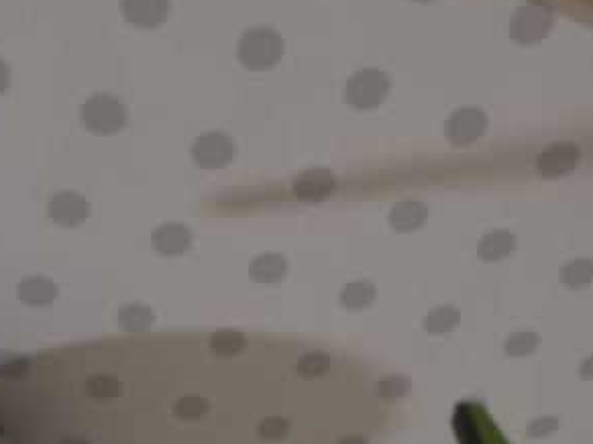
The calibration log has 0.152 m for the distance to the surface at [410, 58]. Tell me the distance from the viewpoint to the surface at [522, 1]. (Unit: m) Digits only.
0.15
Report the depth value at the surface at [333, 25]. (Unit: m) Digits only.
0.145
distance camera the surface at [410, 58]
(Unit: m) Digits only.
0.152
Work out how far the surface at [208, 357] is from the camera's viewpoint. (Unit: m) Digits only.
0.186
